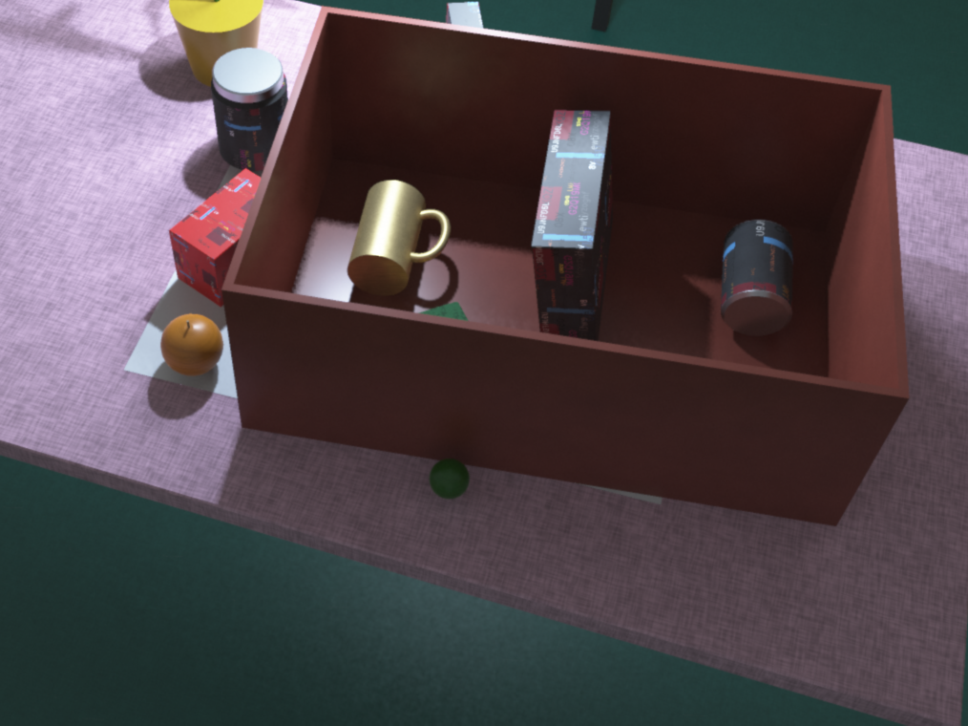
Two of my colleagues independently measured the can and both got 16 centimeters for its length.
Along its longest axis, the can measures 16 centimeters.
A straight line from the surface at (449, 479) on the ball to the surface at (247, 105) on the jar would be 63 centimeters long.
